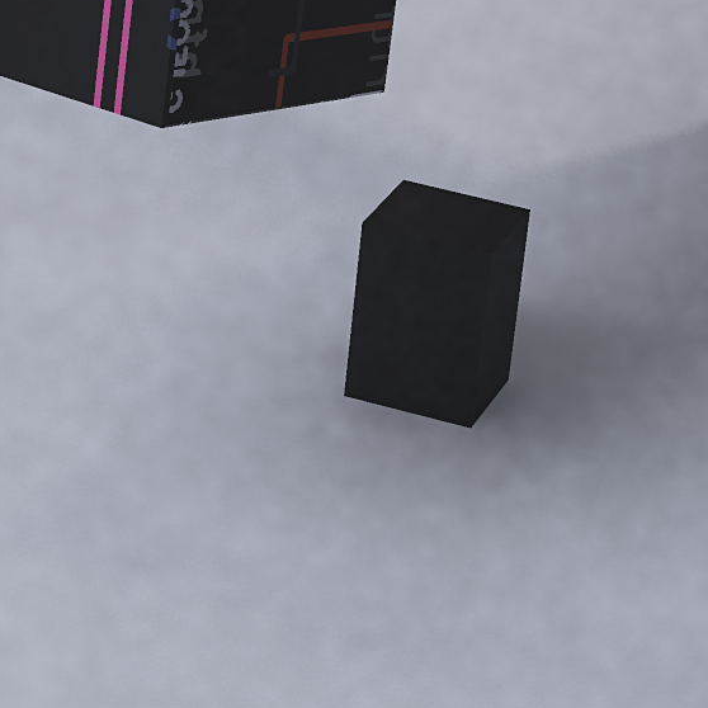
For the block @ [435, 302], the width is 1.6 inches.
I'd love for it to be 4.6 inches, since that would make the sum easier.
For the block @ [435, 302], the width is 1.6 inches.
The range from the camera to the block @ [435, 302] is 33.6 inches.
